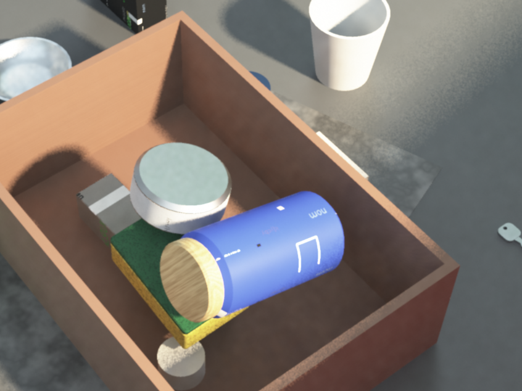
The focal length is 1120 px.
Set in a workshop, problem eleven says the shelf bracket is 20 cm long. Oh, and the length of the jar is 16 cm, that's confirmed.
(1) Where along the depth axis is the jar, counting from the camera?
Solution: 89.5 cm
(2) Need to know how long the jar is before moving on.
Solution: 16 cm
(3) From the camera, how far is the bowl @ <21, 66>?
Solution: 123.4 cm
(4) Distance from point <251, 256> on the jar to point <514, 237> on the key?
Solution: 33.1 cm
